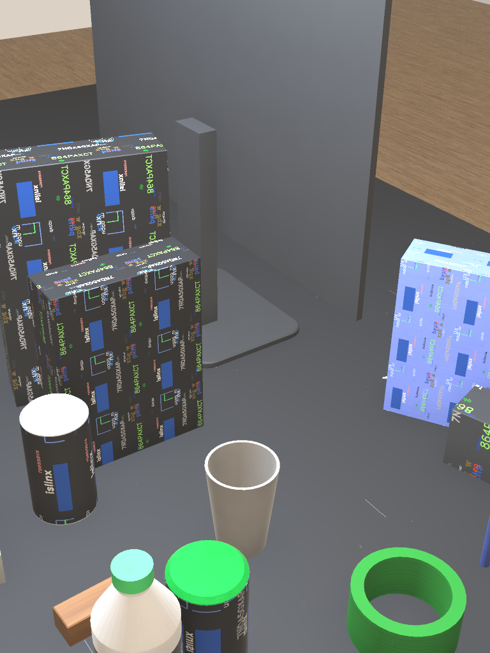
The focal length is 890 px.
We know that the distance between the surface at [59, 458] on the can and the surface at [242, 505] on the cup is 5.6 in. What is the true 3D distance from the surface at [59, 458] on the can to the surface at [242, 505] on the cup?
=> 5.6 in
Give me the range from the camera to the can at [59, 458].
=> 26.2 in
